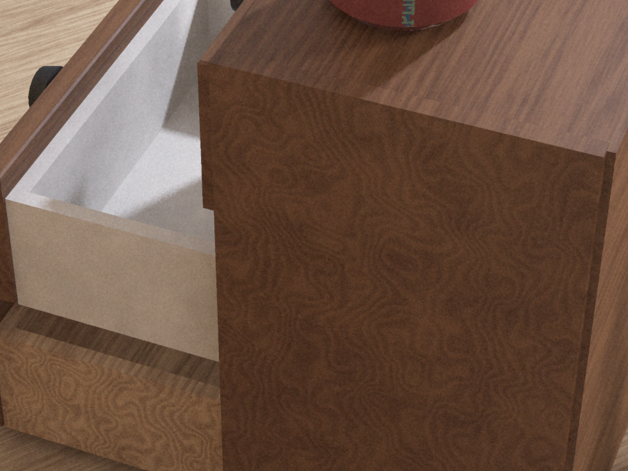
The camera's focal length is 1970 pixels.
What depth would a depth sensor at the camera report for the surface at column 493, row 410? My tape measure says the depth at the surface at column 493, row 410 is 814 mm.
814 mm
